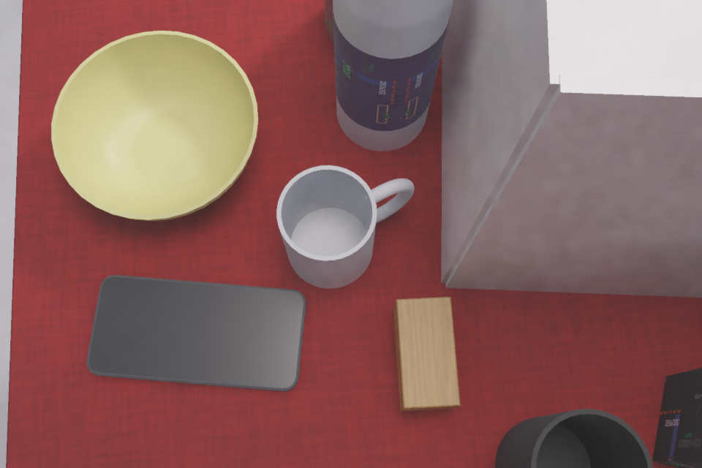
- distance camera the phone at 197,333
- The distance between the lens and the phone at 197,333 is 56.1 centimetres.
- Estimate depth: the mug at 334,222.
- The camera sees the mug at 334,222 at a depth of 59 centimetres.
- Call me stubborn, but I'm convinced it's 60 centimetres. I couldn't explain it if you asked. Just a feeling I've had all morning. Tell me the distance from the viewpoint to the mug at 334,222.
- The mug at 334,222 is at a depth of 59 centimetres.
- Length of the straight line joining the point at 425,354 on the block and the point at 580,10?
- Measured in 3D, the distance from the point at 425,354 on the block to the point at 580,10 is 30.5 centimetres.
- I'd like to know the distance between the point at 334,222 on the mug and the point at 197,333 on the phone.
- Straight-line distance, the point at 334,222 on the mug to the point at 197,333 on the phone: 13.6 centimetres.
